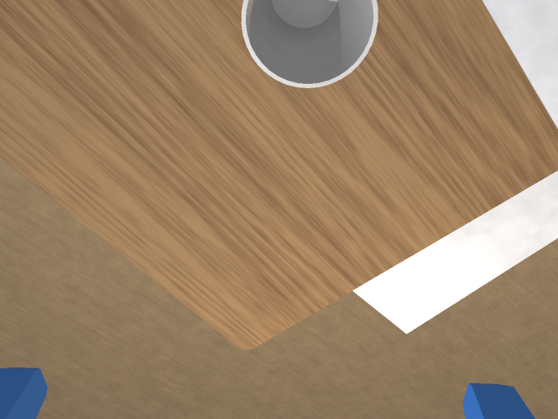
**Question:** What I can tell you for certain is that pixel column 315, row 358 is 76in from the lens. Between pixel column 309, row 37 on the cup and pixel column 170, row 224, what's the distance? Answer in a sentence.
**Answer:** I get 9.9in.

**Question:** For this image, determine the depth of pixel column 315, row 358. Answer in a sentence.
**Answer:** The answer is 76in.

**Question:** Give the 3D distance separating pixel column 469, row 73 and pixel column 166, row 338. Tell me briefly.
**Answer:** Straight line: 65in.

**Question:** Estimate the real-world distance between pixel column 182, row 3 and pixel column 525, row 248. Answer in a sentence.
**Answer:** It comes to 17.1in.

